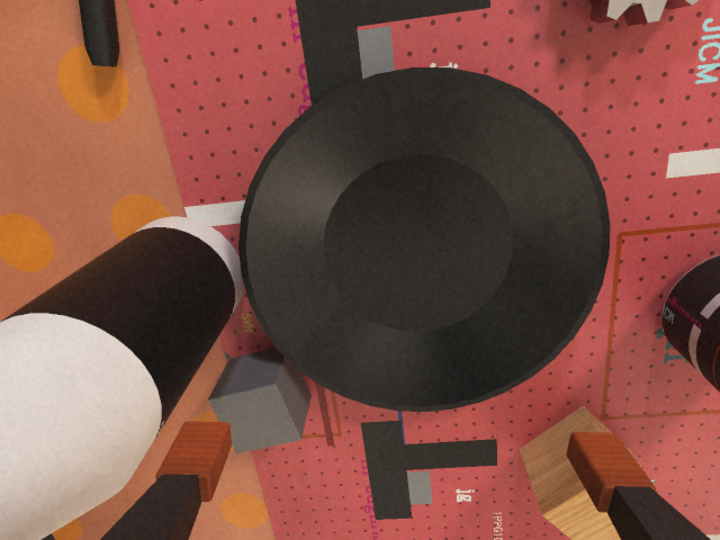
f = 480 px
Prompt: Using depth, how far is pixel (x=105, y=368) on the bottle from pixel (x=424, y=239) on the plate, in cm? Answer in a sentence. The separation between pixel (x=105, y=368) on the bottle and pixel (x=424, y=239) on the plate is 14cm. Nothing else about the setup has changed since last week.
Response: Taking depth into account, pixel (x=105, y=368) on the bottle and pixel (x=424, y=239) on the plate are 14cm apart.

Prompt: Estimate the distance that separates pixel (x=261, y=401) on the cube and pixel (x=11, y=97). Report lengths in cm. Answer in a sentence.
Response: Taking depth into account, pixel (x=261, y=401) on the cube and pixel (x=11, y=97) are 17.5cm apart.

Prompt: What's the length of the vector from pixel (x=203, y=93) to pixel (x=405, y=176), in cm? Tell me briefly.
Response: Going straight from pixel (x=203, y=93) to pixel (x=405, y=176) covers 9.4cm.

